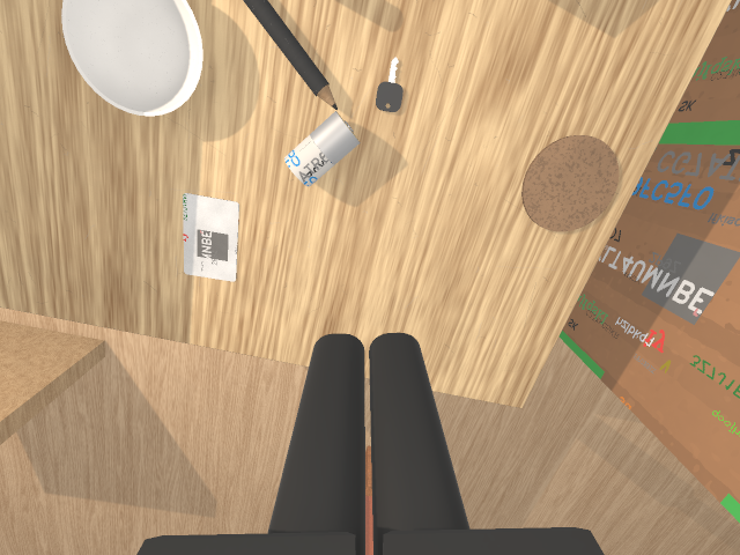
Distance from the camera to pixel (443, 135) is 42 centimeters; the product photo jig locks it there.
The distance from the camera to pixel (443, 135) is 42 centimeters.
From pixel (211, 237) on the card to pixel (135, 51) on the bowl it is 21.4 centimeters.
